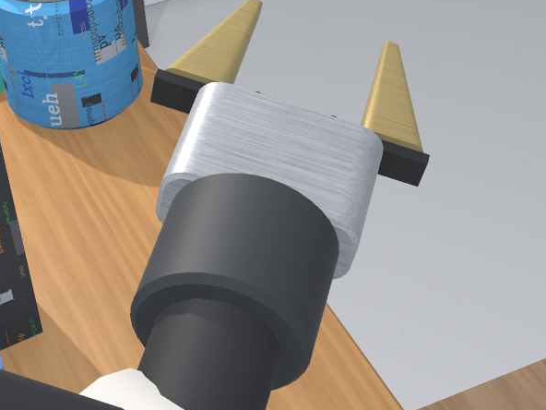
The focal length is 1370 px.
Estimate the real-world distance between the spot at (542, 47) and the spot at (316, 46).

About 38.8cm.

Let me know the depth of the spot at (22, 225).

Depth: 76.4cm.

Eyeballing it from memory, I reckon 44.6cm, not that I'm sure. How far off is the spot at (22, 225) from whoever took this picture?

It's 76.4cm away.

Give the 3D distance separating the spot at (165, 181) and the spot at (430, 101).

My estimate is 173.2cm.

